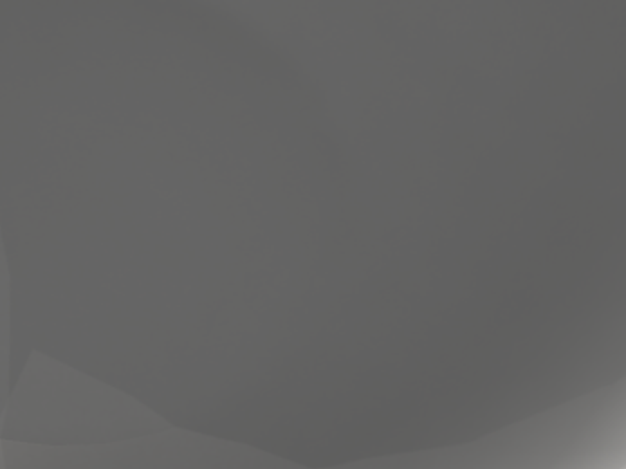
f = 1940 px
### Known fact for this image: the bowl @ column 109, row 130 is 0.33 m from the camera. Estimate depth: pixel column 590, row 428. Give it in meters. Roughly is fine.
0.27 m

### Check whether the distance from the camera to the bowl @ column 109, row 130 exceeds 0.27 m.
Yes

